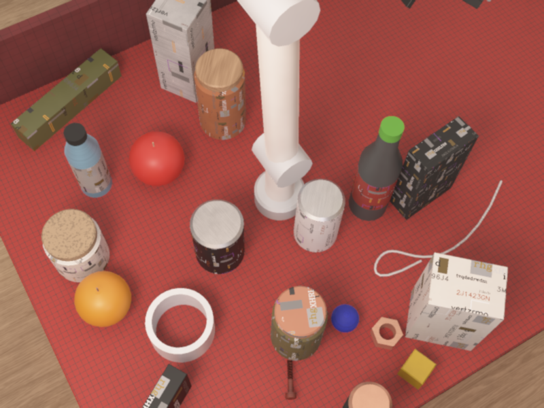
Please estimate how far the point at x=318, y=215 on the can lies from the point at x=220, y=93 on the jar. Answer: It comes to 23.4 cm.
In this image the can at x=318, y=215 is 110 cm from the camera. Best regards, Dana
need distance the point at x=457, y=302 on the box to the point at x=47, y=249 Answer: 59.4 cm
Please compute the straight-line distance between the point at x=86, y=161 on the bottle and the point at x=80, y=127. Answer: I get 5.8 cm.
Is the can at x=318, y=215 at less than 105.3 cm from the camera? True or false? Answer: false
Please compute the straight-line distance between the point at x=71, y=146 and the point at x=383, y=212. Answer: Straight line: 51 cm.
